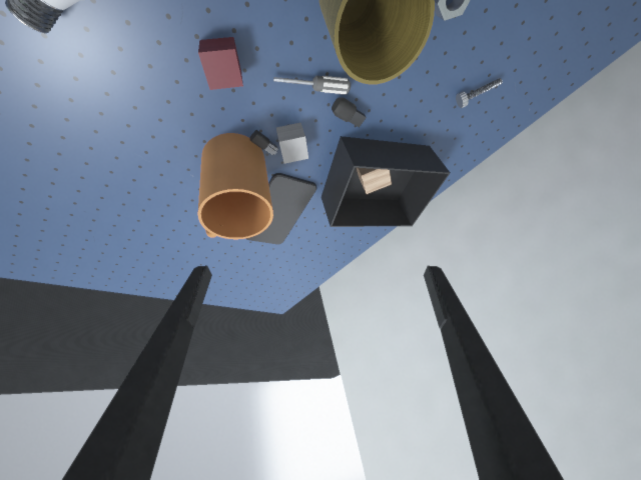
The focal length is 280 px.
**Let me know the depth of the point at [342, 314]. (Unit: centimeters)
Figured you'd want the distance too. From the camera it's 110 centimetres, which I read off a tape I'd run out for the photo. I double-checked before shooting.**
110 centimetres

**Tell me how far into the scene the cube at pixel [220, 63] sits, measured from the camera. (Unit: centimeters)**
about 32.5 centimetres

